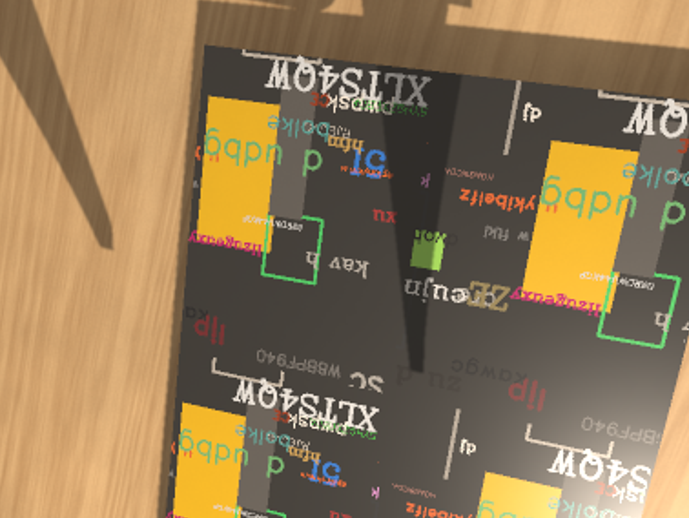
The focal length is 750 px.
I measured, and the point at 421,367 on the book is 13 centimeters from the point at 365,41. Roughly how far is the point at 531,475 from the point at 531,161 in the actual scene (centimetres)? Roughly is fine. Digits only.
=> 12
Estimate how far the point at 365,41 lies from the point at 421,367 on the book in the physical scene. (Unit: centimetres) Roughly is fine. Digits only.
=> 13
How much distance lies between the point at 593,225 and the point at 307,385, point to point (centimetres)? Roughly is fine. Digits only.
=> 13
